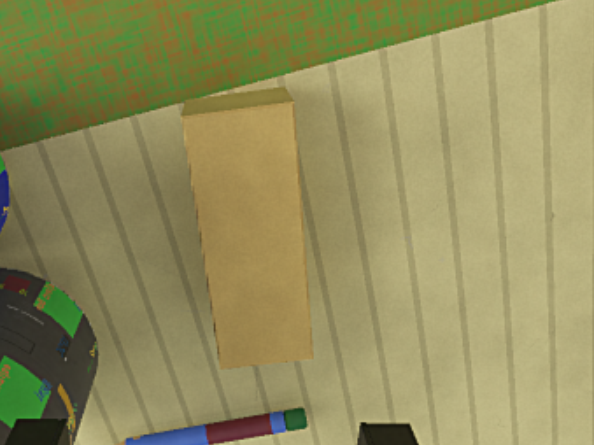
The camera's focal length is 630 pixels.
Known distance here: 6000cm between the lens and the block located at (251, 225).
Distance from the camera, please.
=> 6000cm can't be right. It looks like about 20.4cm.
